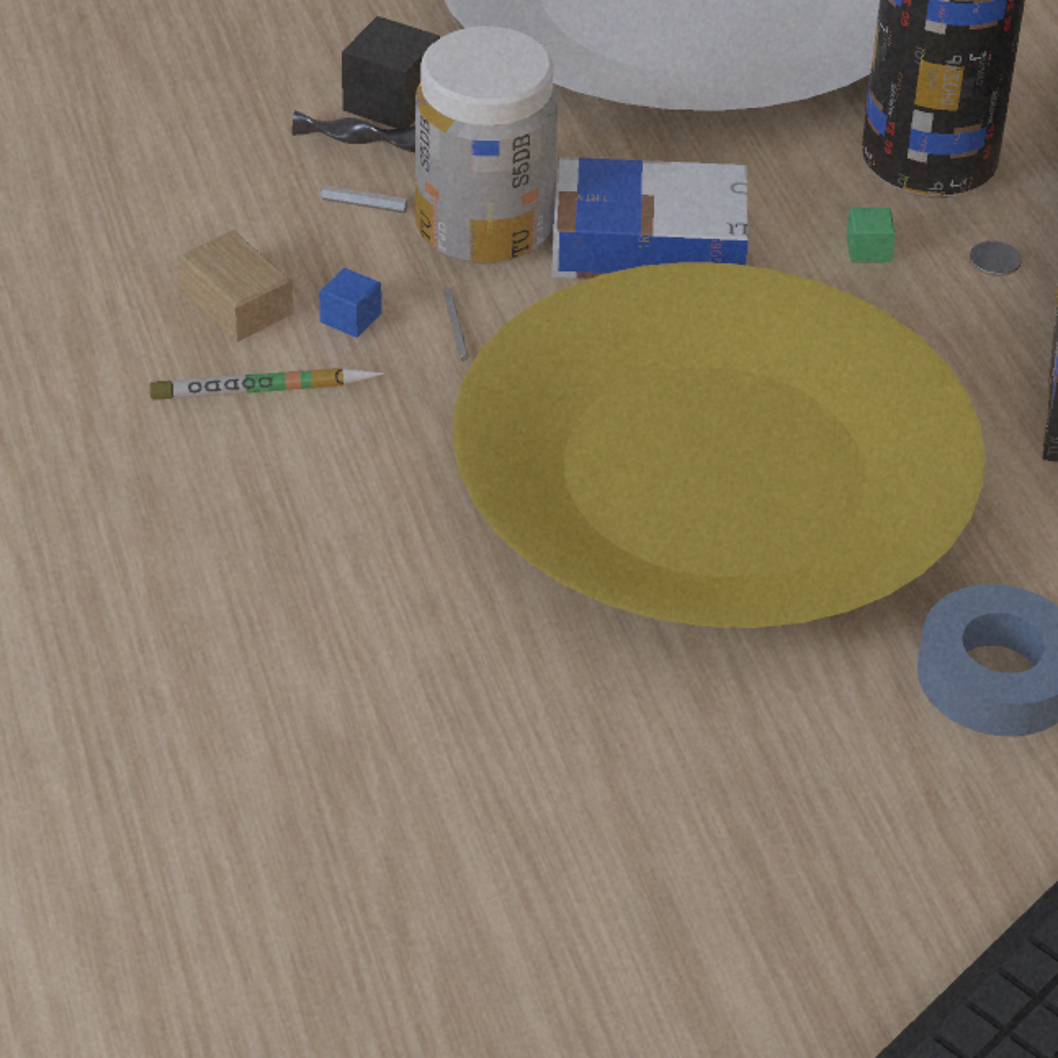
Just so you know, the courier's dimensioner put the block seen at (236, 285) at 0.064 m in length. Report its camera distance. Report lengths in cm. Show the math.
Real size = 6.4 cm (from the question)
Endpoints: (194, 248), (276, 321)
Size in pixels = sqrt((276 - 194)^2 + (321 - 248)^2) = 110 px
Focal length ≈ 2890 px
Depth = focal length * real size / size in pixels = 2890 * 6.4 / 110 = 168.1 cm
